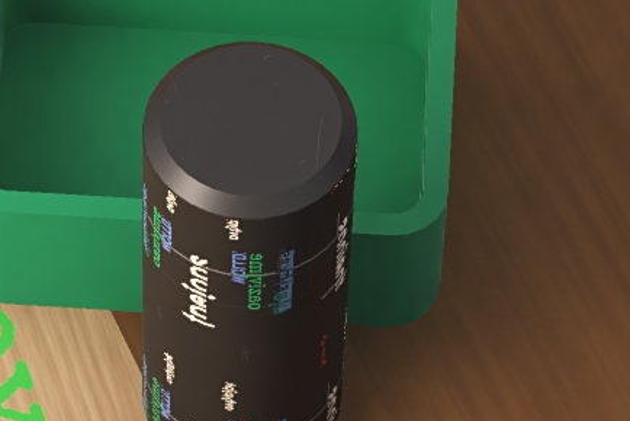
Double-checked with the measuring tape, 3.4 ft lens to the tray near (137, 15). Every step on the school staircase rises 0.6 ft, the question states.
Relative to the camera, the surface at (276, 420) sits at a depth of 3.2 ft.
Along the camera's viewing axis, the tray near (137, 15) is 3.4 ft out.
